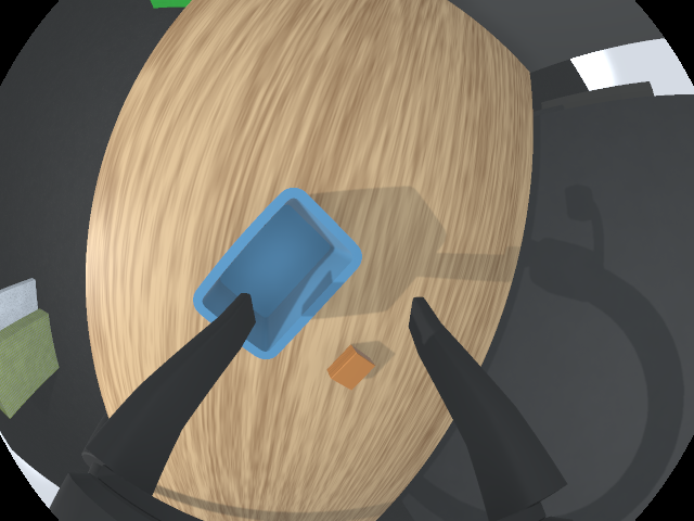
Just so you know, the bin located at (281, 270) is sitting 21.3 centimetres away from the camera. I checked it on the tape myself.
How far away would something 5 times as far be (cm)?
106.5 centimetres
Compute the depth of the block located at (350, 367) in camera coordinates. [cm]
roughly 23.4 centimetres
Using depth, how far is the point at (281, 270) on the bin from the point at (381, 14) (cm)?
roughly 34.3 centimetres
